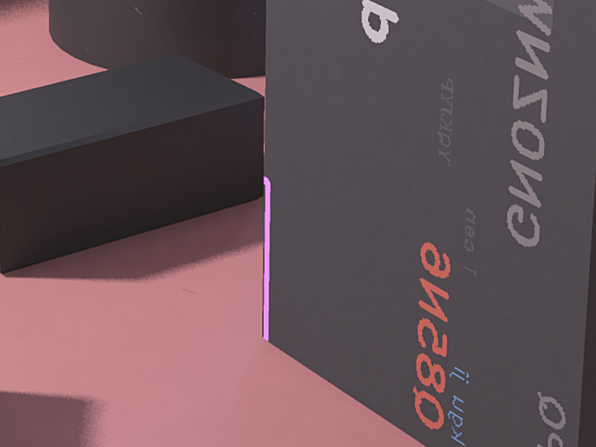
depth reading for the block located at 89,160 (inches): 21.6
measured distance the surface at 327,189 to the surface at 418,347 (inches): 1.4
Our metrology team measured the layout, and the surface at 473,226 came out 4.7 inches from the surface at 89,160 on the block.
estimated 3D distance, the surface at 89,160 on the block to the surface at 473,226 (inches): 4.7
